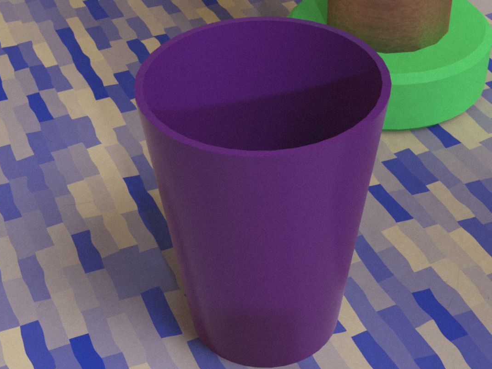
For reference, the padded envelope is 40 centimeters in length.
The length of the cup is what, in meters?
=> around 0.131 metres
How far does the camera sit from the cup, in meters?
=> around 0.297 metres
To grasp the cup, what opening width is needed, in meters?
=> around 0.076 metres
